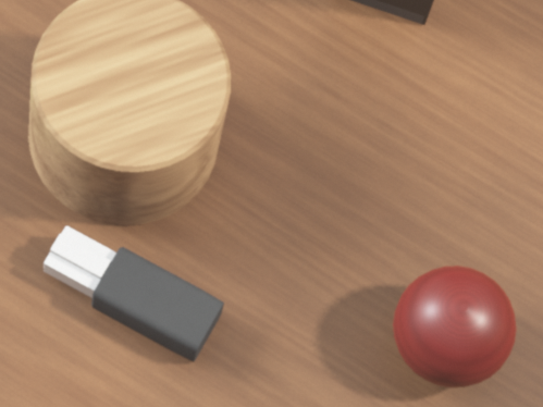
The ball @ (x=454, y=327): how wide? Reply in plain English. Approximately 3 centimetres.
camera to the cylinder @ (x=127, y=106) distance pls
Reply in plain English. Roughly 68 centimetres from the viewpoint.
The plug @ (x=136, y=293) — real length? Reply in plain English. Probably 5 centimetres.
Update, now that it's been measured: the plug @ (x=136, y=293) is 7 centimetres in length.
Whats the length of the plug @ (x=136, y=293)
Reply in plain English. 7 centimetres.
